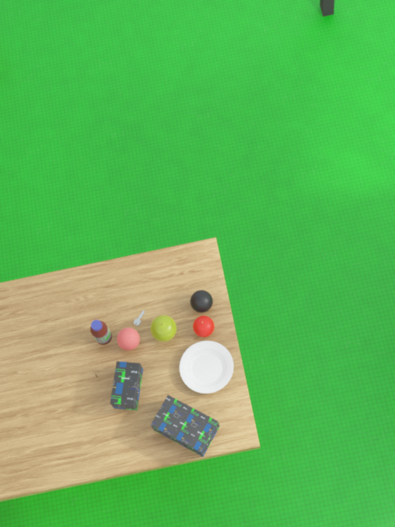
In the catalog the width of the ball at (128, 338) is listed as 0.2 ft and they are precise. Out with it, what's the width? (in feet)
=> You said it's 0.2 ft.
